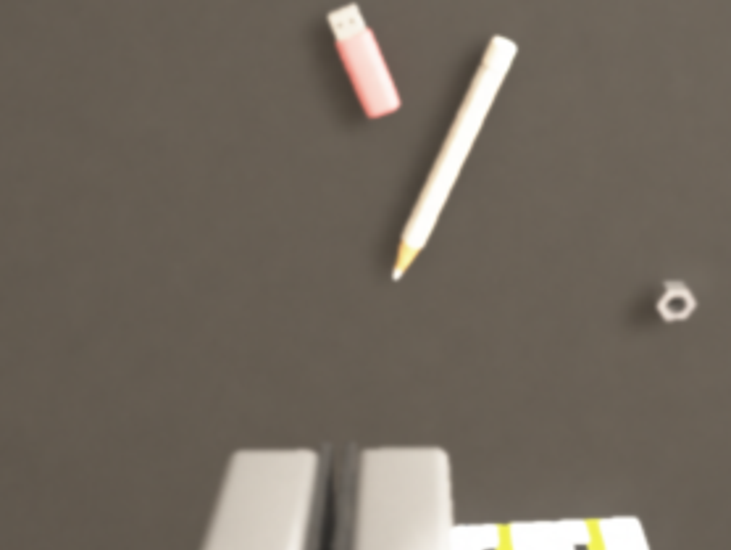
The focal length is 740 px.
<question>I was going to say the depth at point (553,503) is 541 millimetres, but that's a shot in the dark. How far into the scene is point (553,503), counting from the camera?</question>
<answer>roughly 438 millimetres</answer>
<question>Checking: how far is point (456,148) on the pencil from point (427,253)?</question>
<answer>roughly 60 millimetres</answer>
